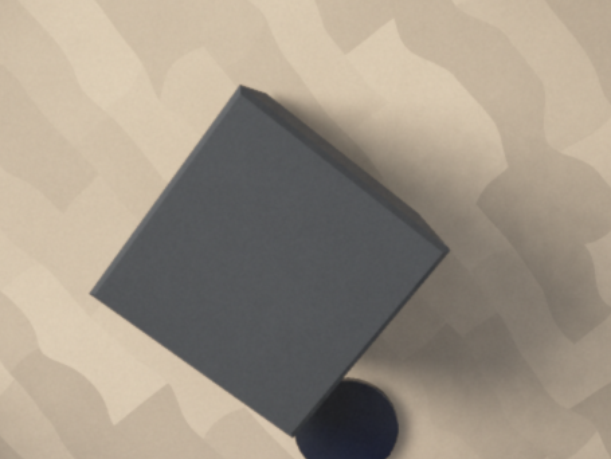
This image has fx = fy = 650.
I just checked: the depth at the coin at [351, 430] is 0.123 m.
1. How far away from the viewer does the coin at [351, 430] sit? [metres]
0.123 m
